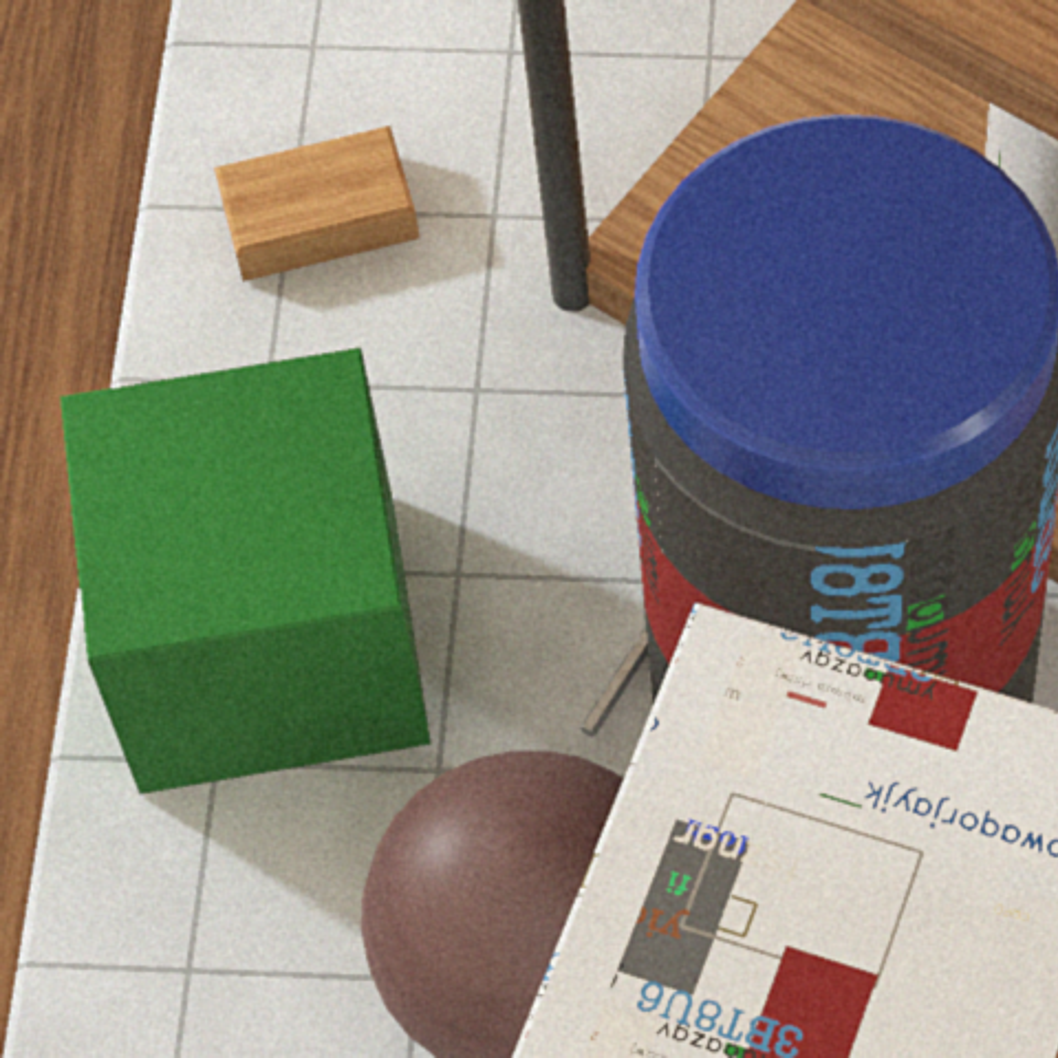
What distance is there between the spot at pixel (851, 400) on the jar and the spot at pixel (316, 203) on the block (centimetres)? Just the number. 20.7
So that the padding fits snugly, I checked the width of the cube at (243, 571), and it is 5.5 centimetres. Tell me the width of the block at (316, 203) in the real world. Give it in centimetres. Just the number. 2.4
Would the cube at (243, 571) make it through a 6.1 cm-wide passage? Yes
